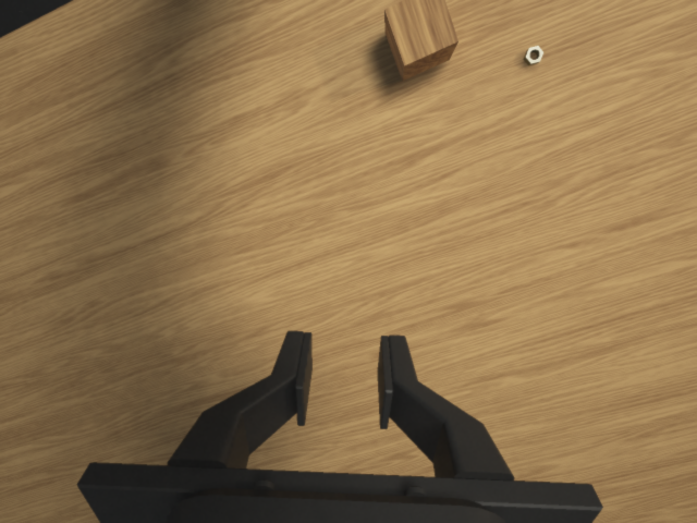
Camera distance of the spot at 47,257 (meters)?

Around 0.42m.

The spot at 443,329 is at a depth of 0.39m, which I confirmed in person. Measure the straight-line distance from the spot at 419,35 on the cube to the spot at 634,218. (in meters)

Around 0.25m.

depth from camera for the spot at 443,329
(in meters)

0.39m.

